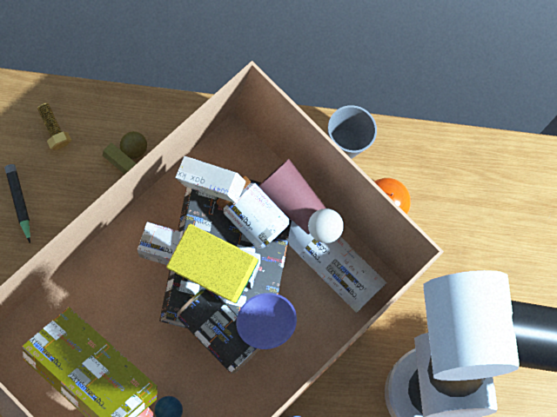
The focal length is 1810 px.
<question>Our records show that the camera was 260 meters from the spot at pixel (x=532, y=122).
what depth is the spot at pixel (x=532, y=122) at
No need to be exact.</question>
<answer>260 meters can't be right. It looks like about 3.6 meters.</answer>
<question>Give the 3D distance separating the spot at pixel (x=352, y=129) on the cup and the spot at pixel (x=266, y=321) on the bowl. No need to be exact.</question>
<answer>0.4 meters.</answer>
